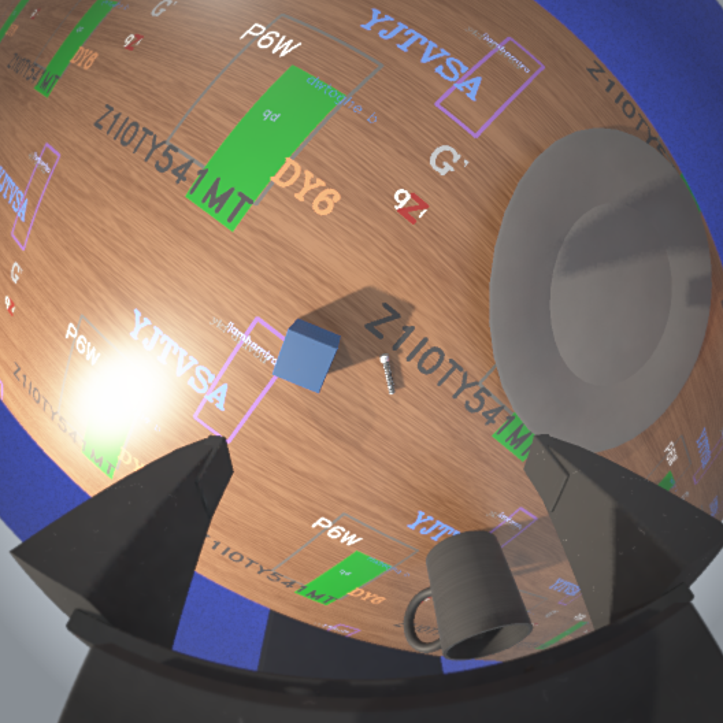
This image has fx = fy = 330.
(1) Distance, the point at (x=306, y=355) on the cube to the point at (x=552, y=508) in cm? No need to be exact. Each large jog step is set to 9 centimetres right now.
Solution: I get 13 centimetres.
